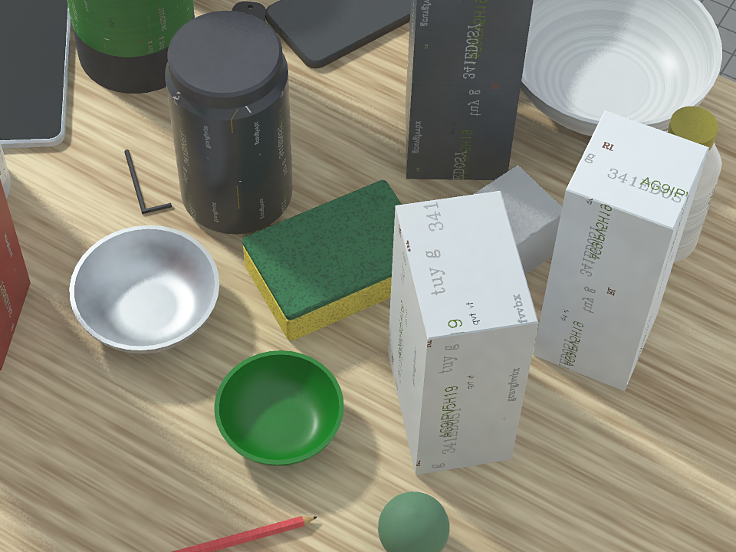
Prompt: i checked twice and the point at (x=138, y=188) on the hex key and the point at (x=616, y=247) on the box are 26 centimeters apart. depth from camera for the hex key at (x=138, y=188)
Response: 79.8 centimeters.

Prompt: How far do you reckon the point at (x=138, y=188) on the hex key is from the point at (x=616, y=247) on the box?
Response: 26 centimeters.

